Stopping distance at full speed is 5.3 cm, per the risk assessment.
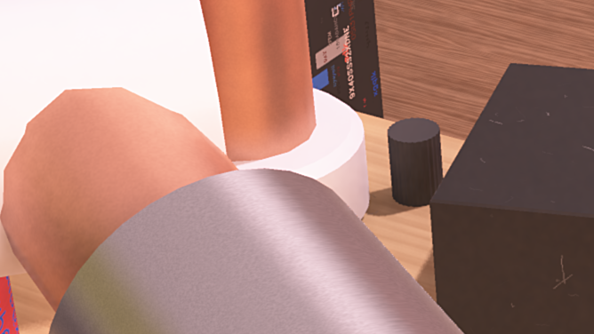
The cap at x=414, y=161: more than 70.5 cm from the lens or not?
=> yes
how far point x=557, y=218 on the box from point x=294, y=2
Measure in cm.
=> 13.8 cm
